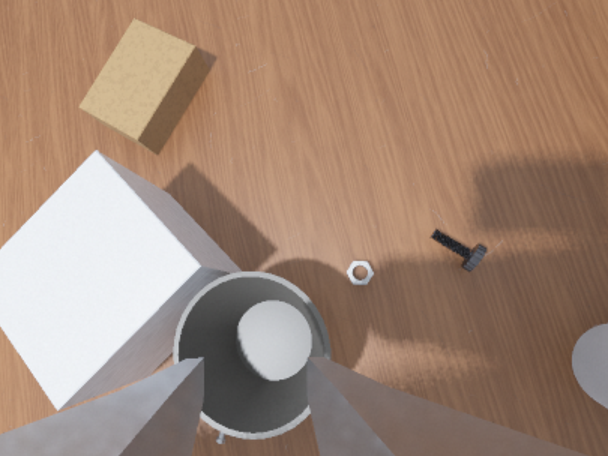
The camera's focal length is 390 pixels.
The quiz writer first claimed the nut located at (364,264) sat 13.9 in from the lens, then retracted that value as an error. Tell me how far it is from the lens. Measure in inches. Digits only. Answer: 10.9
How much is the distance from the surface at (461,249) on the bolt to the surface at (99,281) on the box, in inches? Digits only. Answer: 8.9
